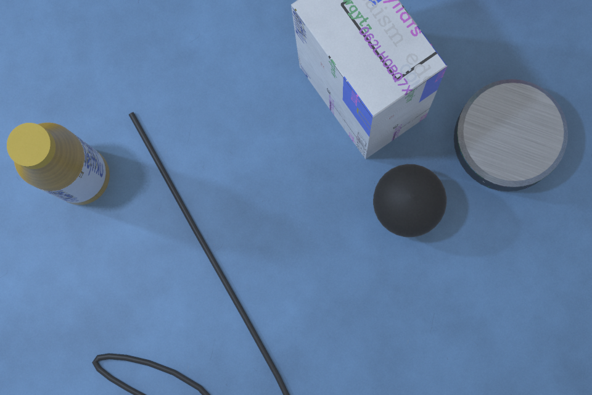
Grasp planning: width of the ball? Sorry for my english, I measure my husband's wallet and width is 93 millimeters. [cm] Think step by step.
Depth ≈ 77.7 cm
Edge pixels: (373, 200), (446, 200)
Size in the image = 446 - 373 = 73 px
Focal length ≈ 1020 px
True size = depth × size in the image / focal length = 77.7 × 73 / 1020 = 5.6 cm
